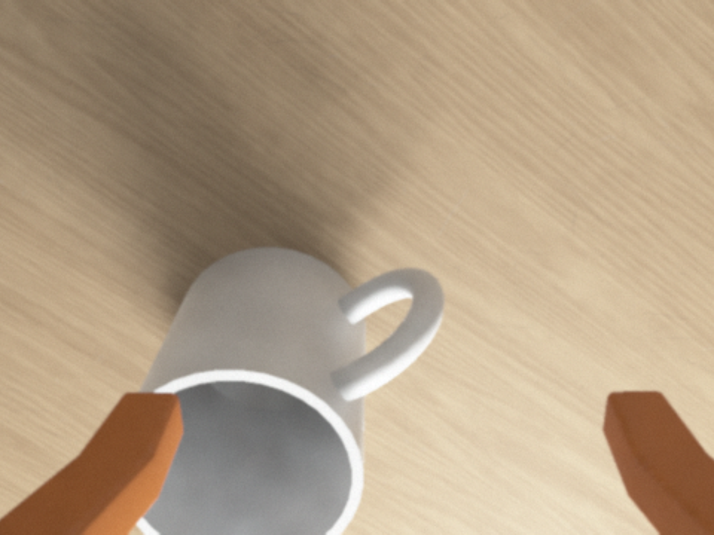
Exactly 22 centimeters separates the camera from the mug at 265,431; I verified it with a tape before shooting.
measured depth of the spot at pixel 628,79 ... 19.1 centimeters
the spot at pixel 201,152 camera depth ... 20.2 centimeters
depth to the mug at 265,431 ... 22 centimeters
